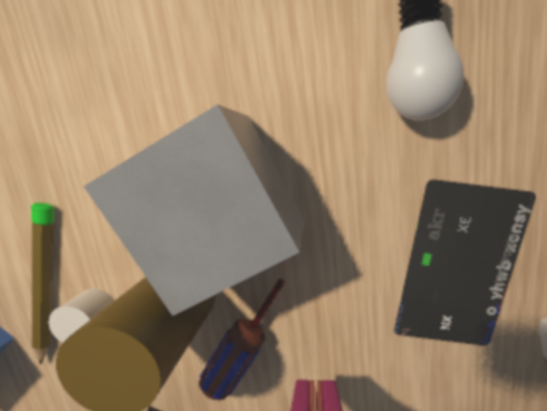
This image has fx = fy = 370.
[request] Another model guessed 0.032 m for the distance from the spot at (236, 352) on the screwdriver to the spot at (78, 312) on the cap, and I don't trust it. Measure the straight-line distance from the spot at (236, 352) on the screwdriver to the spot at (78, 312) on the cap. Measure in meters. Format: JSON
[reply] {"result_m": 0.081}
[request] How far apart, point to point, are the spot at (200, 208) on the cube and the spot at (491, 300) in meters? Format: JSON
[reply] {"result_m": 0.158}
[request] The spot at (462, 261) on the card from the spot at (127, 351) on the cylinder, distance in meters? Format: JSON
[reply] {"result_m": 0.161}
